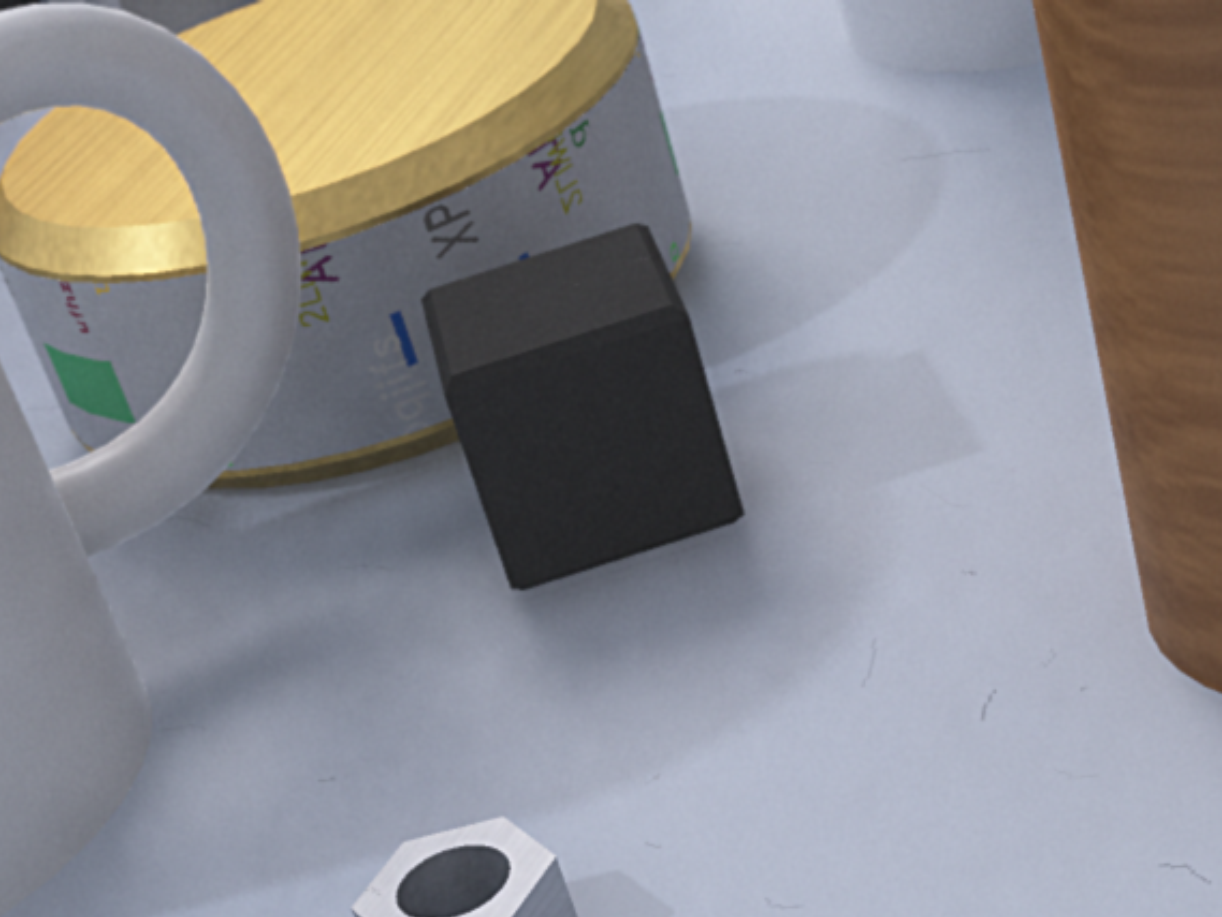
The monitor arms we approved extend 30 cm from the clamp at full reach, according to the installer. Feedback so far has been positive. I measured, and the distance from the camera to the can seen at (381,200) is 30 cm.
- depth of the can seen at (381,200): 30 cm
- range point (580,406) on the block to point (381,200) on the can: 4.3 cm
